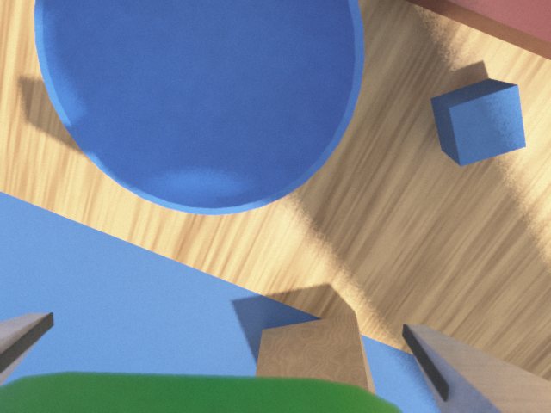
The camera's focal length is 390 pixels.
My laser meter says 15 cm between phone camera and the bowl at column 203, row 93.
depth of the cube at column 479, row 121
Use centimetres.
12.9 cm.
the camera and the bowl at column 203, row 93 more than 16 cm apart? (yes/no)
No.
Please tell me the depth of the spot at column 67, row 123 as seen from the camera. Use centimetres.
13.3 cm.
